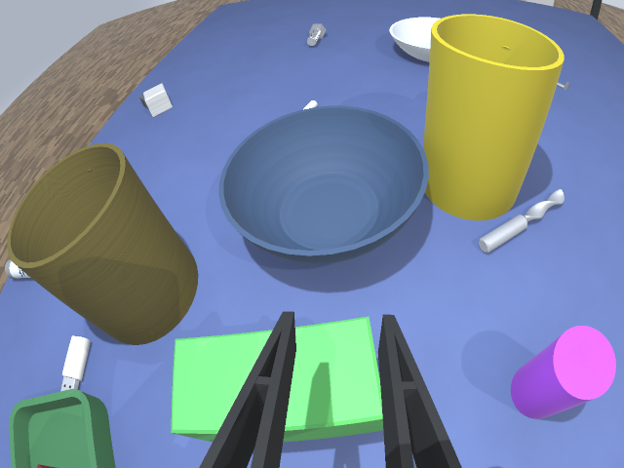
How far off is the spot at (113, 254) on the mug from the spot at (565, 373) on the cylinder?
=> About 20 centimetres
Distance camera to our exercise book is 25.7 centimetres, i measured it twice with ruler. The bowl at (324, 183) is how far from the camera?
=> About 25.1 centimetres
